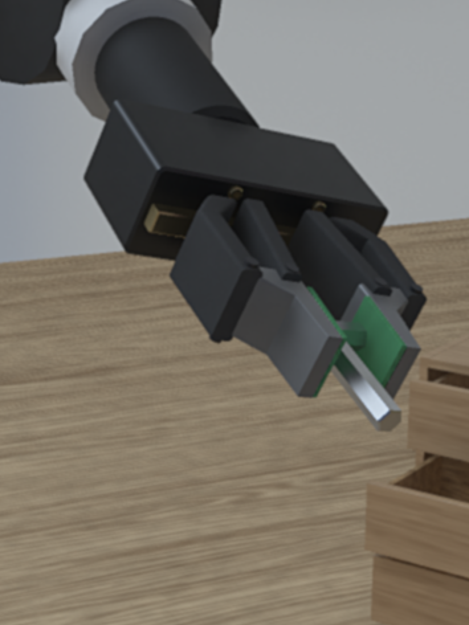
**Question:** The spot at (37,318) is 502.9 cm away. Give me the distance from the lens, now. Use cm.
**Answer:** 502.9

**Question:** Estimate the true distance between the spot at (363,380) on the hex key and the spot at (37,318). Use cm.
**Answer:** 455.8

